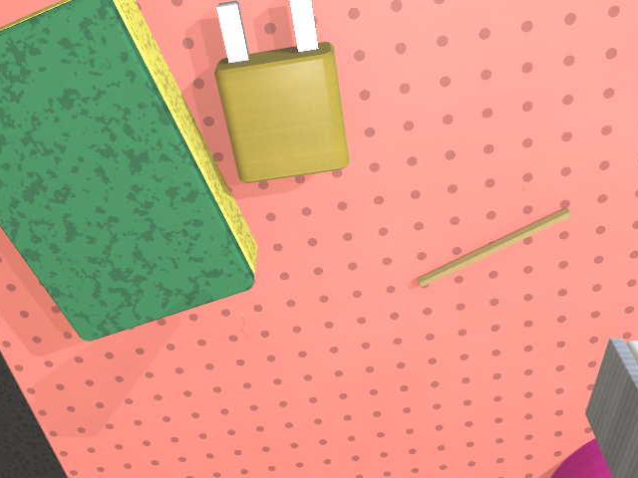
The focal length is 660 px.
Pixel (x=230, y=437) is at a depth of 30.5 cm.
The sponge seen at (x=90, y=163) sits 20.5 cm from the camera.
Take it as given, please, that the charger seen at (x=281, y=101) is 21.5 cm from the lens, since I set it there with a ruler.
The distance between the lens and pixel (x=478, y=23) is 22.1 cm.
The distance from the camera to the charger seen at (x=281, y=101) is 21.5 cm.
